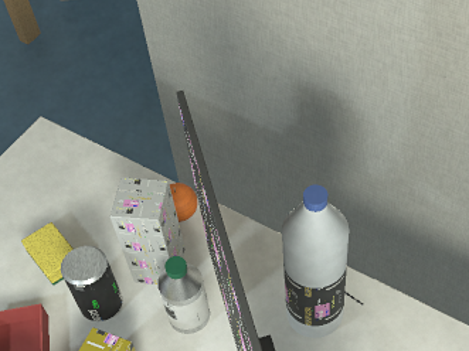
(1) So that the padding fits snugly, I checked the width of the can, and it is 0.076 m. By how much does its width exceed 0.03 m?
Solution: 0.046 m.
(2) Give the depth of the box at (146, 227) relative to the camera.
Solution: 1.359 m.
